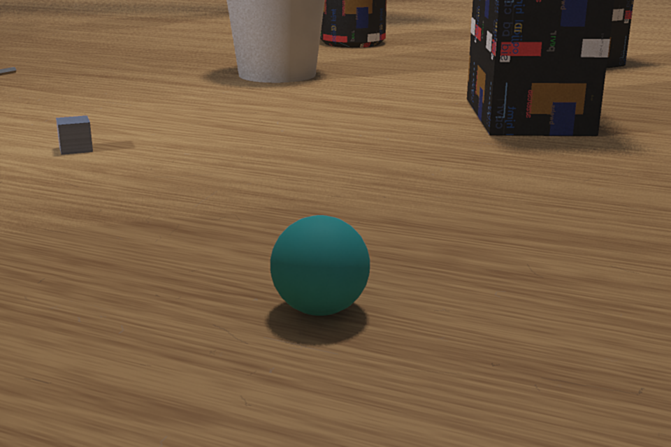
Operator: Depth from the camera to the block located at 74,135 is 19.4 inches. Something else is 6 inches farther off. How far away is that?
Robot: That comes to 25.4 inches.
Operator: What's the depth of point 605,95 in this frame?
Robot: It's 25.9 inches away.
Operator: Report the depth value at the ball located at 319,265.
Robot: Depth: 11.1 inches.
